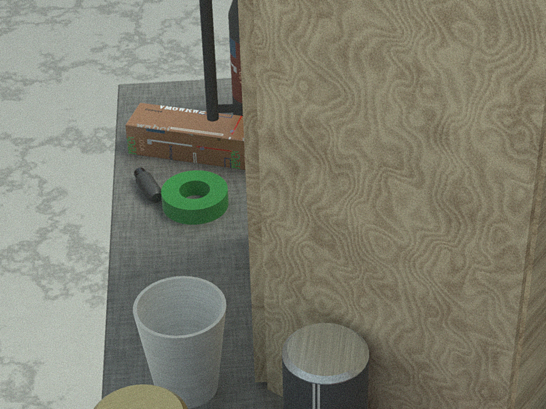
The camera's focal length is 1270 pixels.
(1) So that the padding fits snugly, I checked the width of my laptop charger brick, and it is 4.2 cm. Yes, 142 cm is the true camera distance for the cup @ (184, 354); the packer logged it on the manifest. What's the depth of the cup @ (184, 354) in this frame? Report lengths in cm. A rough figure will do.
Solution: 142 cm
